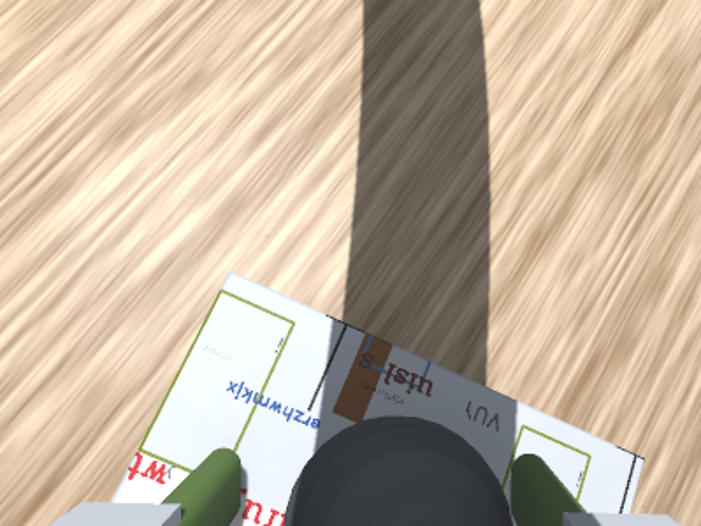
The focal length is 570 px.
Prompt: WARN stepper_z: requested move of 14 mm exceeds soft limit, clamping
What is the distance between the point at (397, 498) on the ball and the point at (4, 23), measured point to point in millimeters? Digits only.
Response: 257

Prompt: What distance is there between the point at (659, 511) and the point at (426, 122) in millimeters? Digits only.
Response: 202

